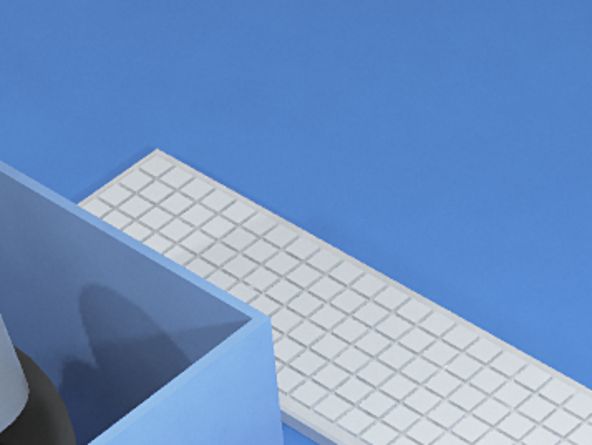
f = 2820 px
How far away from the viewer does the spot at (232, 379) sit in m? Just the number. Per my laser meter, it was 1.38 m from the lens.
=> 1.38
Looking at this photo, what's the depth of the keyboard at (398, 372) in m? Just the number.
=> 1.63
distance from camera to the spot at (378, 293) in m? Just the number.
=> 1.69
